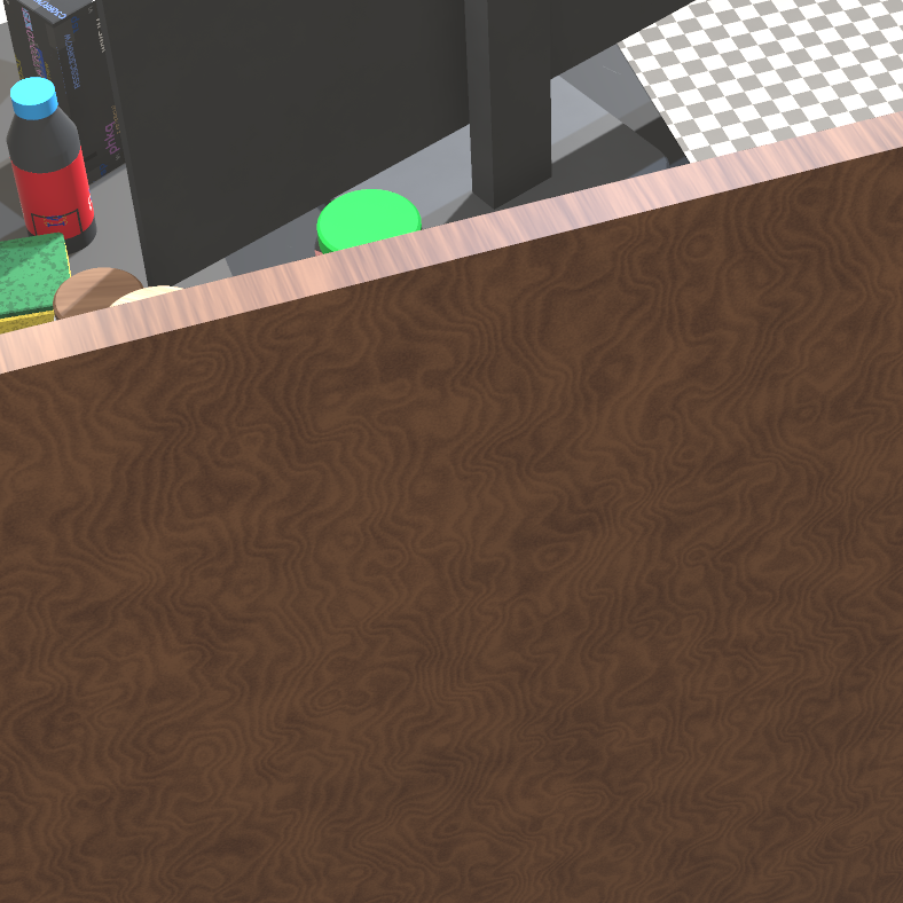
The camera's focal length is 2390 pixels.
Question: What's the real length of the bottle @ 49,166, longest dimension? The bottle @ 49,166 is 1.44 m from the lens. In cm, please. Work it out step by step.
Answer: Distance from the camera ≈ 144.0 cm (your figure)
Edges: (30, 78), (61, 231)
Size in pixels = √((61 - 30)² + (231 - 78)²) = 156 px
True size = distance from the camera × size in pixels / focal length = 144.0 × 156 / 2390 = 9.4 cm
